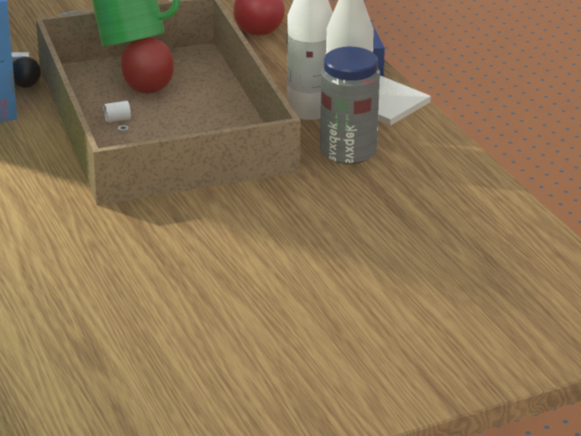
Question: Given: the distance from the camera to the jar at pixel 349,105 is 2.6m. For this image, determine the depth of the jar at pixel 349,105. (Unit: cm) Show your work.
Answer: Depth = 260.0 cm (from the question)
Answer: 260.0 cm
